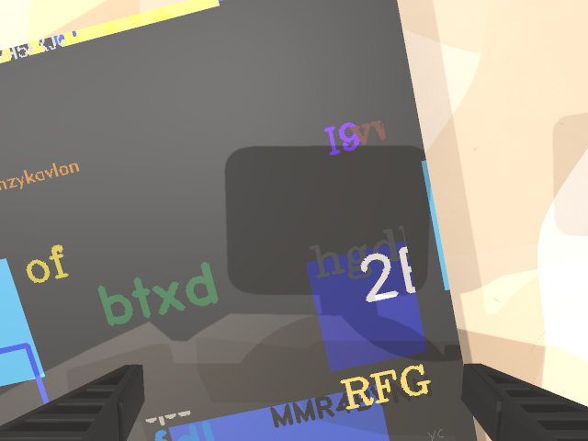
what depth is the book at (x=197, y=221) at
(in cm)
13.6 cm

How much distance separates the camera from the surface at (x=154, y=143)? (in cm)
13.2 cm

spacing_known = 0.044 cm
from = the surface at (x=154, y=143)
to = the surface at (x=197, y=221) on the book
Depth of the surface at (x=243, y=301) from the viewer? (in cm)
14 cm

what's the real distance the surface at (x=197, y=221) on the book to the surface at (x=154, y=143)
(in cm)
I think there's been a mix-up: it looks like 2.6 cm, not 0.044 cm.

